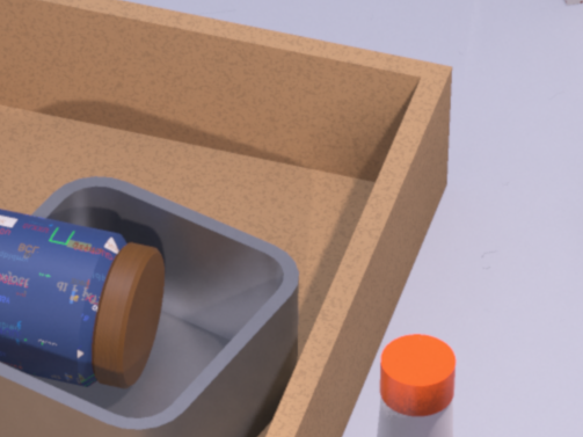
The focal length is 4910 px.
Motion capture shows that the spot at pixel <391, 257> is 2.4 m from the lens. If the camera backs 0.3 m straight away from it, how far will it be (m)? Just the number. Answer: 2.7
